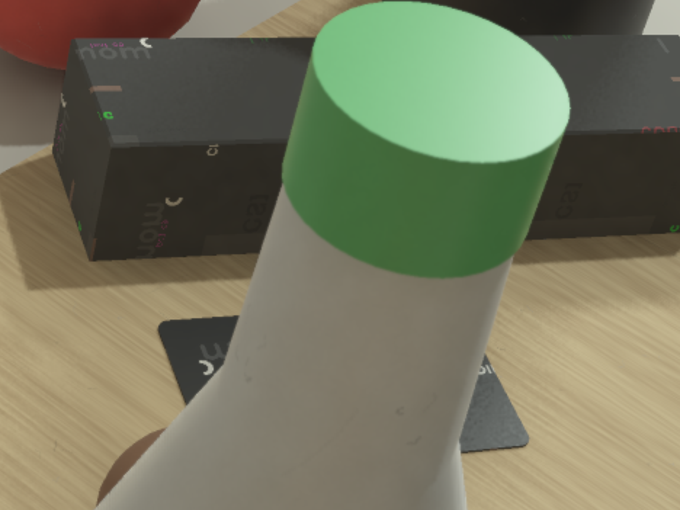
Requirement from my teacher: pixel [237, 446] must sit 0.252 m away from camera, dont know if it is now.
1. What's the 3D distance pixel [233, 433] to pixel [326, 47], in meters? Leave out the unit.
0.054
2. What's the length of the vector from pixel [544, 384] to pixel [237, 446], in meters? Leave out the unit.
0.299
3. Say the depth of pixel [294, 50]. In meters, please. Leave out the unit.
0.572
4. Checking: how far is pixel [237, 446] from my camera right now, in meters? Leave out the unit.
0.26
